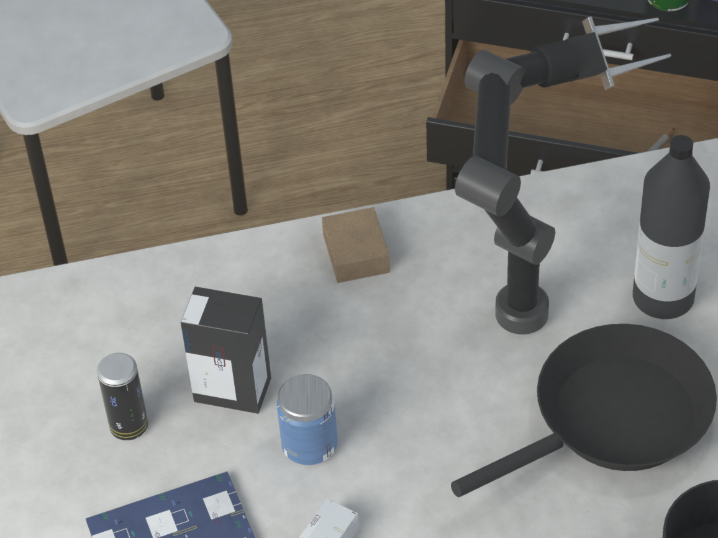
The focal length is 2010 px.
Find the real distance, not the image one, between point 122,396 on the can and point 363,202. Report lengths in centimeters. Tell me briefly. Straight line: 141 centimeters.
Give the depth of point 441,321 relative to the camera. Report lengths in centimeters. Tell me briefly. Maybe 284 centimeters.
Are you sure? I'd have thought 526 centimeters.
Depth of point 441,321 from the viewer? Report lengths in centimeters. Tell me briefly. Roughly 284 centimeters from the viewpoint.
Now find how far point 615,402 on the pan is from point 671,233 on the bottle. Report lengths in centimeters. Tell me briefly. Looks like 24 centimeters.
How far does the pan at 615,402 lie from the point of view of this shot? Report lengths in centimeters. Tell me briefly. I'd estimate 273 centimeters.
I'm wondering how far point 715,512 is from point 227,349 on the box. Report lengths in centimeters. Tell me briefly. Just about 67 centimeters.
